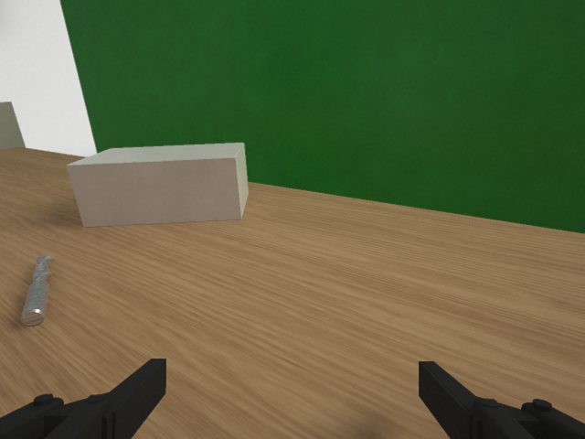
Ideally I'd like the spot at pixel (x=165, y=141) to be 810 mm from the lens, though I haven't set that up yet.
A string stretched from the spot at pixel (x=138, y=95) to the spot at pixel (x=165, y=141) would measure 146 mm.
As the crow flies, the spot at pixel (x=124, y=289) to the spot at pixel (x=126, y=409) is 157 mm.
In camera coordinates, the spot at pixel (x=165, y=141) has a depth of 928 mm.
